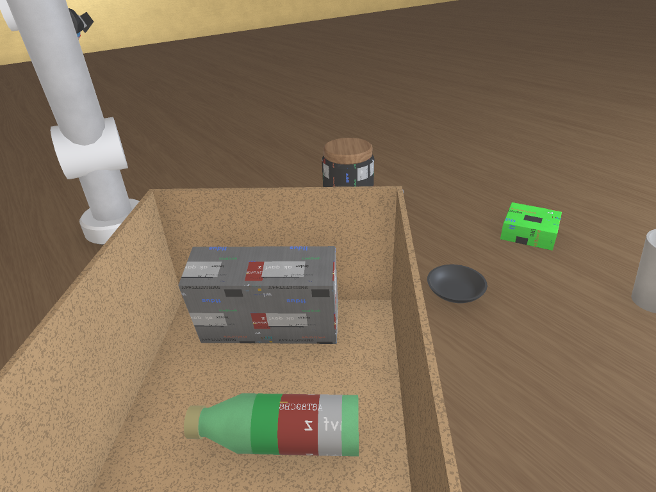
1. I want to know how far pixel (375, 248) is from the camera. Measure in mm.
574 mm
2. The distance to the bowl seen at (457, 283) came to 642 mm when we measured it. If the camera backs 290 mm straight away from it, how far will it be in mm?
932 mm
